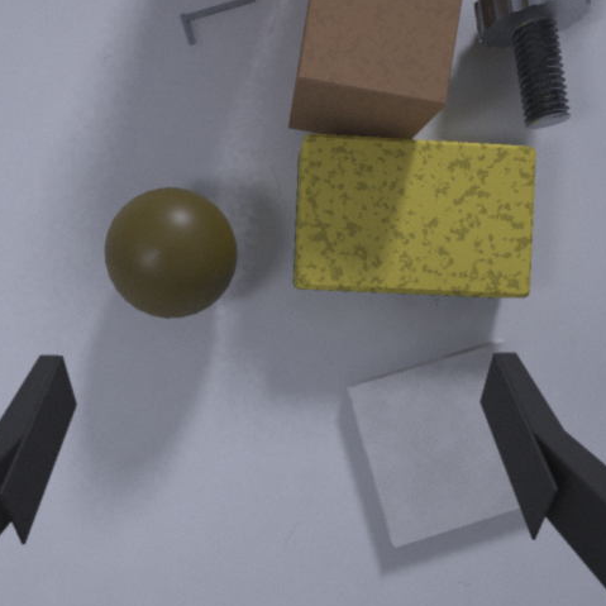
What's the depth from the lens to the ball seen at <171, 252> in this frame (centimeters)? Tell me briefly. Close to 22.8 centimeters.
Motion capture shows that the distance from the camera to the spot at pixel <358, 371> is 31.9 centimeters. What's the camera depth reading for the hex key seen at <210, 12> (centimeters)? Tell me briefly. Depth: 30.7 centimeters.
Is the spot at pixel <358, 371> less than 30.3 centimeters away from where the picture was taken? No.
